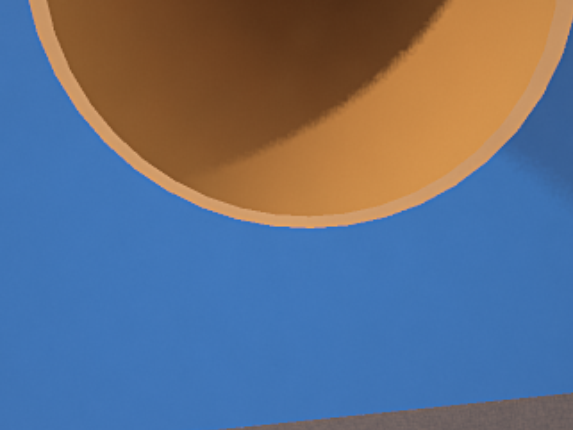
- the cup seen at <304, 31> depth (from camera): 169 millimetres.
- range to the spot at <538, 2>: 97 millimetres.
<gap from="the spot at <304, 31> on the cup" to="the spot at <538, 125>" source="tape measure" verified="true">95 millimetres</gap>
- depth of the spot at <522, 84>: 102 millimetres.
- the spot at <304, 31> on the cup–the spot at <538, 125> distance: 95 millimetres.
